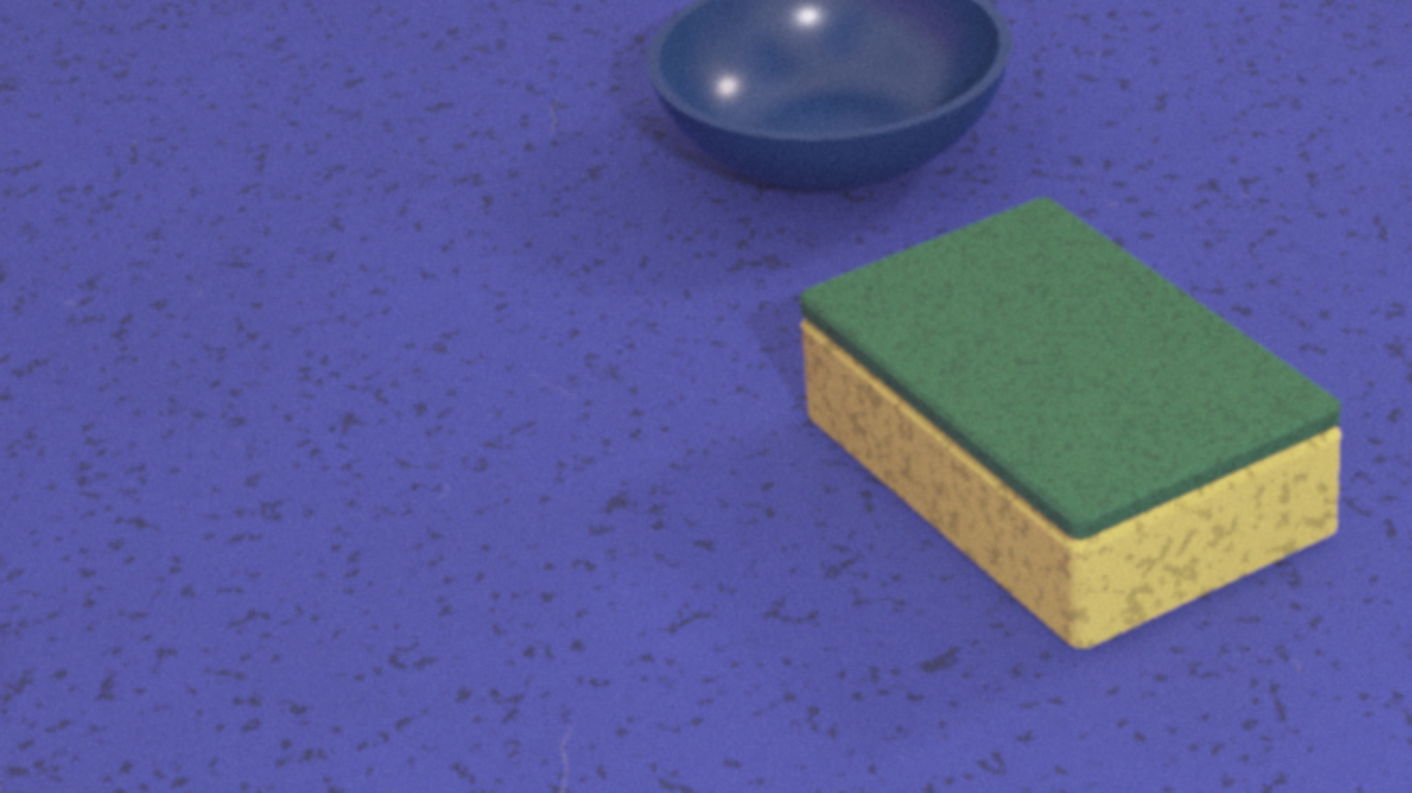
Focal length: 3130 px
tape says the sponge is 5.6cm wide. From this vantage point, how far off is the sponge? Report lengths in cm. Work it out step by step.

True span ≈ 5.6 cm (from the question)
Opposite edges: (955, 541), (1177, 286)
Apparent span = √((1177 - 955)² + (541 - 286)²) = 338 px
Distance = focal length · true span / apparent span = 3130 · 5.6 / 338 = 51.9 cm
